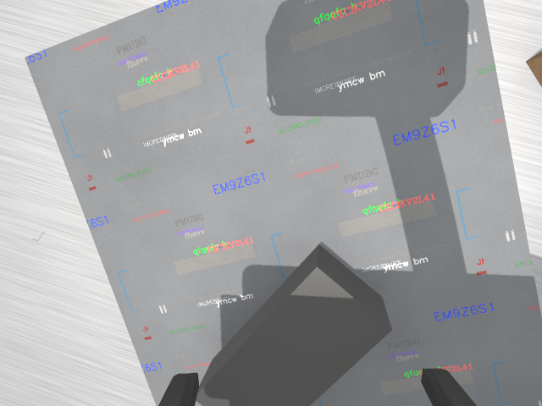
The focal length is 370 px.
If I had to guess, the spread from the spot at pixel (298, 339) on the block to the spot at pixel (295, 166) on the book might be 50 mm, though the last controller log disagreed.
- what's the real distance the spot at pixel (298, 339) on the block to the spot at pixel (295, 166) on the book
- Between the spot at pixel (298, 339) on the block and the spot at pixel (295, 166) on the book, the distance is 64 mm.
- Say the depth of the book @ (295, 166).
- The camera depth at the book @ (295, 166) is 144 mm.
